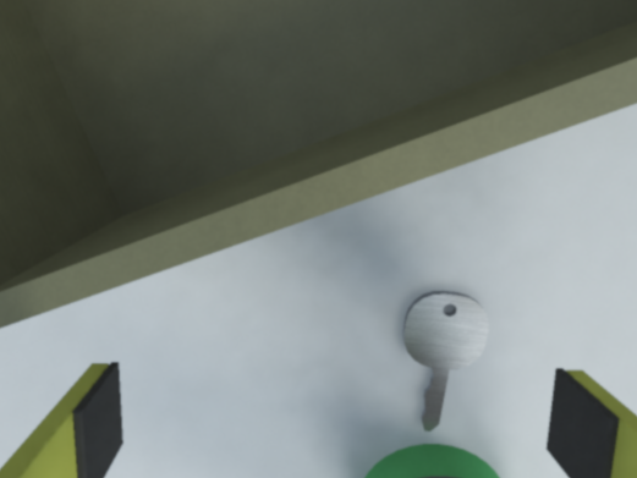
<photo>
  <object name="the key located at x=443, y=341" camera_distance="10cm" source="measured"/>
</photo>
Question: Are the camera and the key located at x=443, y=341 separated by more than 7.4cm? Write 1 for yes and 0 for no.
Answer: 1

